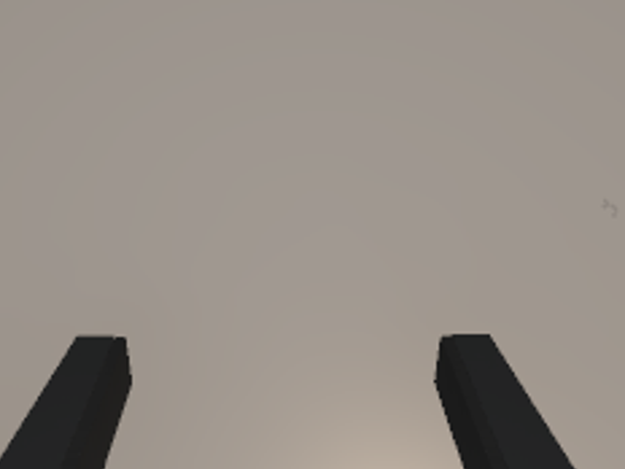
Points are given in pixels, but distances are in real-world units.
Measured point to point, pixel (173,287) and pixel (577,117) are 0.083 metres apart.
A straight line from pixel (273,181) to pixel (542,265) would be 0.053 metres long.
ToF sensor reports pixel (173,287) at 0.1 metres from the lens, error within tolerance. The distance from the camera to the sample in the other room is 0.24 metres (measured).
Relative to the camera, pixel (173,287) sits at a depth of 0.1 metres.
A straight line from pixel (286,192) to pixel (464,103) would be 0.038 metres long.
